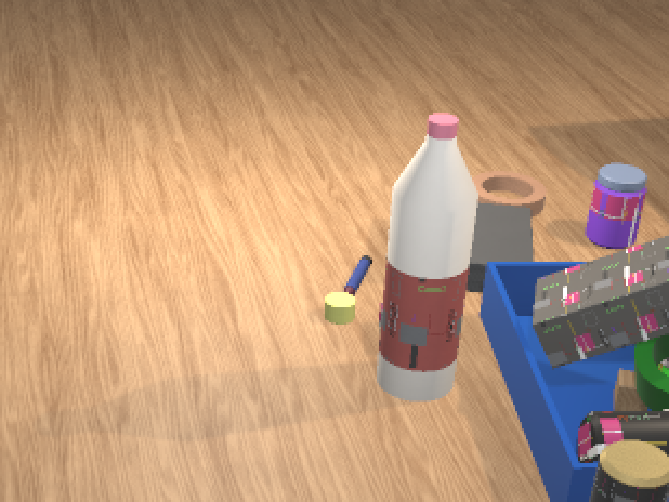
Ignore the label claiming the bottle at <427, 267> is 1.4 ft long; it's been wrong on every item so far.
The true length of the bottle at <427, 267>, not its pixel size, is 1 ft.
